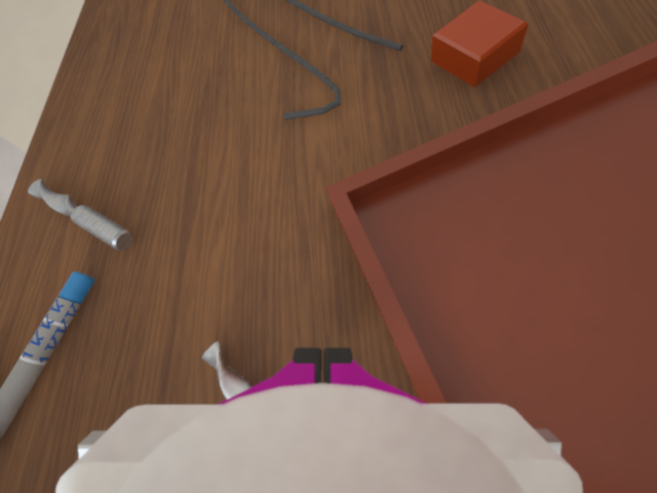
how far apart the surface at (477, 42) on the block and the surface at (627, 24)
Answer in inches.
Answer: 3.3 inches
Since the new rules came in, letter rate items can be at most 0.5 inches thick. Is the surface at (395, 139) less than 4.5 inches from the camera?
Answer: no
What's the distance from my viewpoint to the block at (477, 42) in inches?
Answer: 6.8 inches
